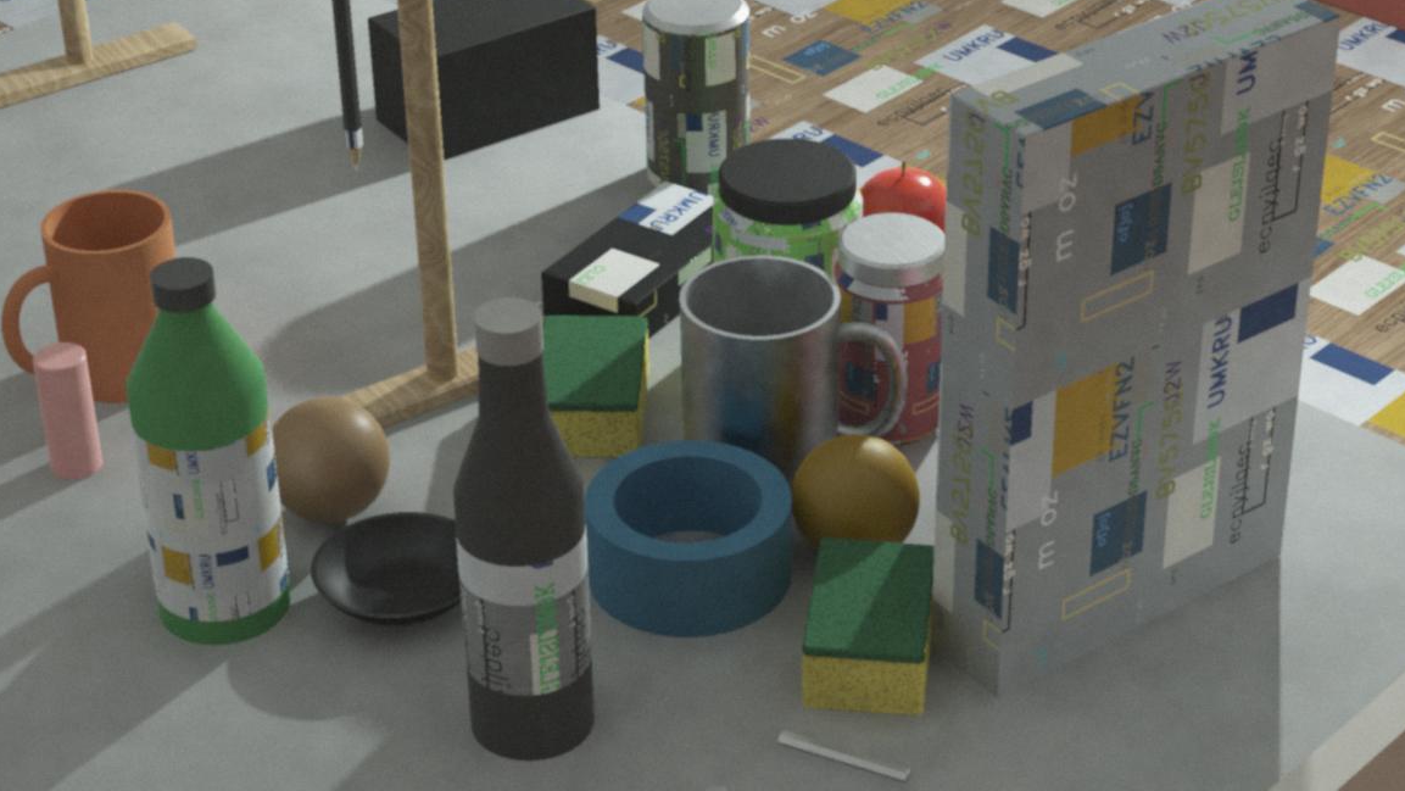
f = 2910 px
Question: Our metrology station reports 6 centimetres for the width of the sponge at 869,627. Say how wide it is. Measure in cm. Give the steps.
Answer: Physical span ~ 6.0 cm (your figure)
So the width is 6.0 cm.
